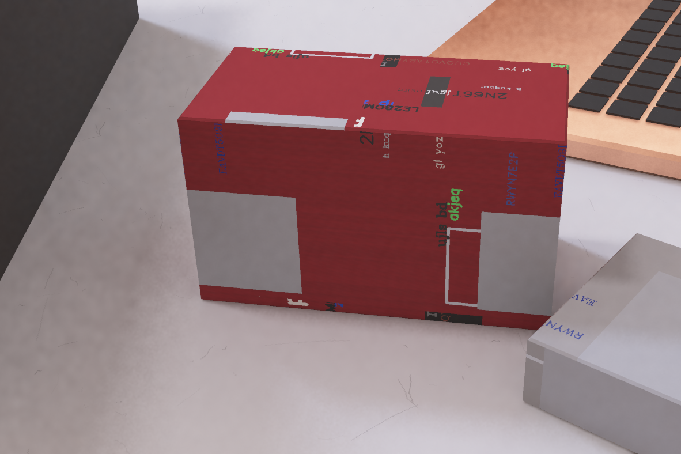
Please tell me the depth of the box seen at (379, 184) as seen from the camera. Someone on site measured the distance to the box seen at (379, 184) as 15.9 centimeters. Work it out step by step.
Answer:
Distance from the camera = 15.9 cm (your figure)
So the depth is 15.9 cm.
